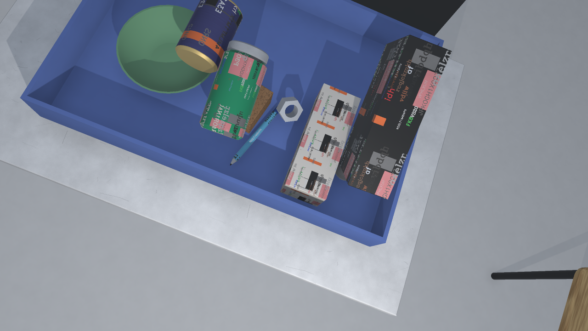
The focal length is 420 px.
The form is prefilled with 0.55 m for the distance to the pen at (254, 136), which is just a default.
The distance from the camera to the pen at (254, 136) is 0.742 m.
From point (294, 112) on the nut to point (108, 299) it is 1.107 m.
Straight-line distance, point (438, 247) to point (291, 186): 1.232 m.
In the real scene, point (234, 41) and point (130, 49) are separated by 0.211 m, point to point.
